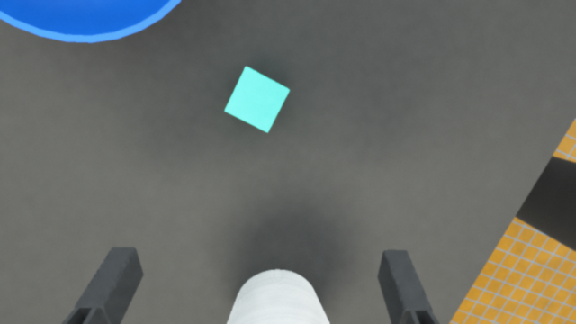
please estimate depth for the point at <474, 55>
200 millimetres

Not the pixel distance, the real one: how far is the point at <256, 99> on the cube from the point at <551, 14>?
185 millimetres

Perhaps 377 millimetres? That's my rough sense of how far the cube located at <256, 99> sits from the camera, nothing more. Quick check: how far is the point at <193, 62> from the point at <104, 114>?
62 millimetres

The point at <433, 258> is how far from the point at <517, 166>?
85 millimetres

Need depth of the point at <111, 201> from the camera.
210 millimetres

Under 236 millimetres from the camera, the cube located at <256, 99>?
Yes

